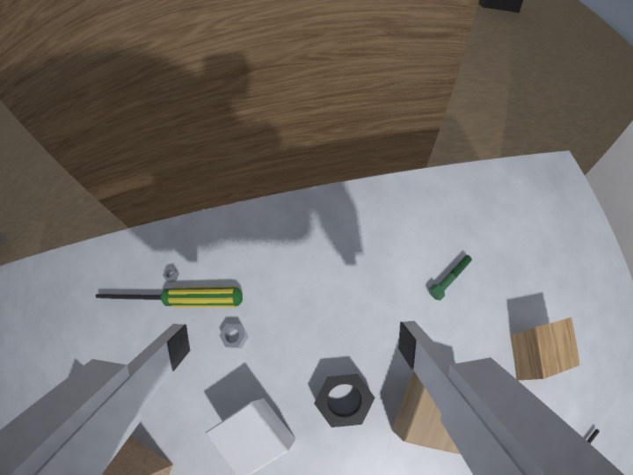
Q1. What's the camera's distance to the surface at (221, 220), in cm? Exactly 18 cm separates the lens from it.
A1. 18 cm

